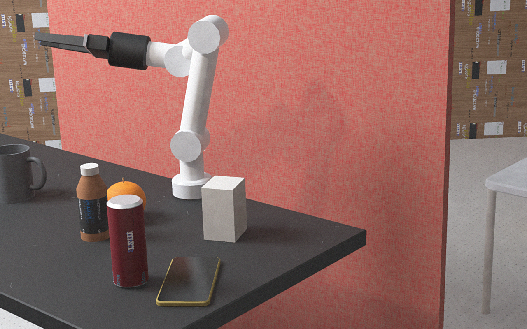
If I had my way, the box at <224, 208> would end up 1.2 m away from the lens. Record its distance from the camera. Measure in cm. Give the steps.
Actual size ≈ 7.8 cm
Opposite edges: (202, 209), (246, 208)
Size in the image = sqrt((246 - 202)^2 + (209 - 208)^2) = 44 px
Focal length ≈ 890 px
Distance from the camera = focal length * actual size / size in the image = 890 * 7.8 / 44 = 157.8 cm
